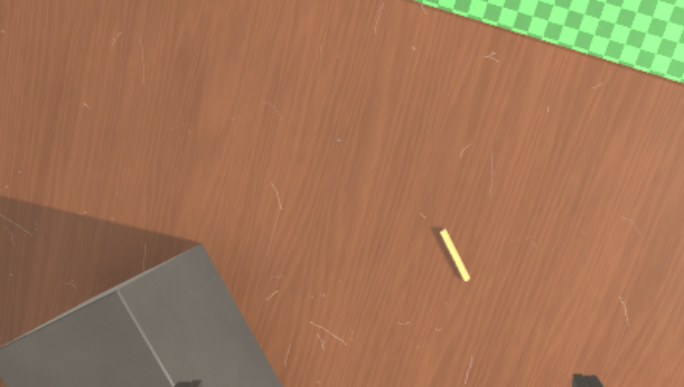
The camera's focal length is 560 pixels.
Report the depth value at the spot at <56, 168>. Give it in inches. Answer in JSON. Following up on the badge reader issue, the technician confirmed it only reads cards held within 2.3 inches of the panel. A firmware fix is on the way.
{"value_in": 14.9}
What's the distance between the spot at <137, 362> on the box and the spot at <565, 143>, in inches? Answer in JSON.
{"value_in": 9.6}
